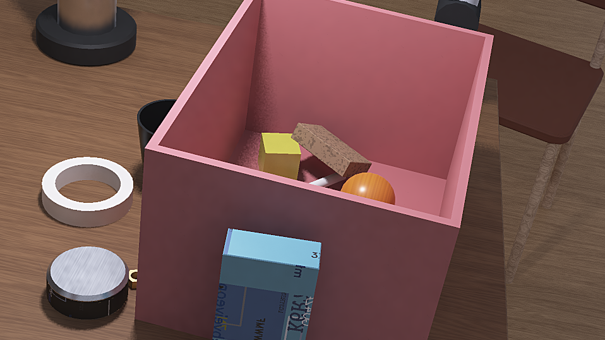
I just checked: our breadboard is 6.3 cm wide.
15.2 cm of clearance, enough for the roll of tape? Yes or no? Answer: Yes
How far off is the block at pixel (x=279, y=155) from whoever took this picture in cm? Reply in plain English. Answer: The depth of the block at pixel (x=279, y=155) is 128.4 cm.
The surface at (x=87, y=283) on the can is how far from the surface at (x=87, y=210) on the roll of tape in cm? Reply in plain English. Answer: As the crow flies, the surface at (x=87, y=210) on the roll of tape to the surface at (x=87, y=283) on the can is 13.5 cm.
